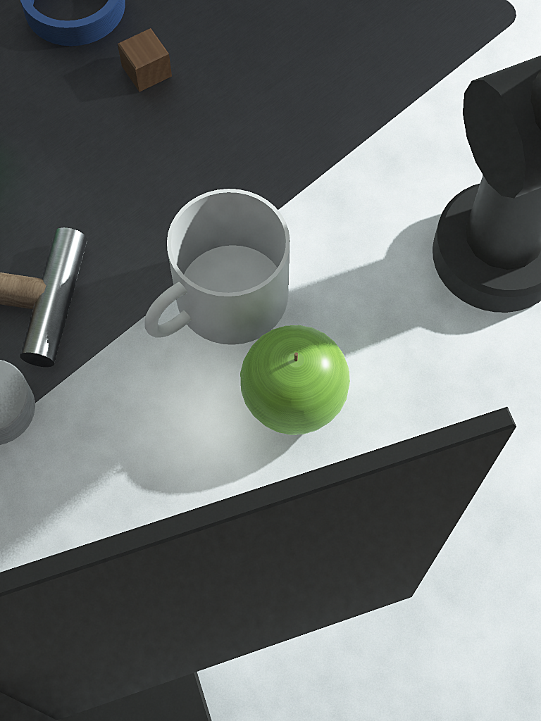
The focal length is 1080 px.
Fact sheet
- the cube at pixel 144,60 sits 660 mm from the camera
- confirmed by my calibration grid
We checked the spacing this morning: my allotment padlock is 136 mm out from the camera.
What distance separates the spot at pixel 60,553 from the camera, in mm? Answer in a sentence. The distance from the camera to the spot at pixel 60,553 is 261 mm.
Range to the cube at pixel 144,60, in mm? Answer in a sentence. The z-distance from the camera to the cube at pixel 144,60 is 660 mm.
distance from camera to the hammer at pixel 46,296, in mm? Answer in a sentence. The camera sees the hammer at pixel 46,296 at a depth of 601 mm.
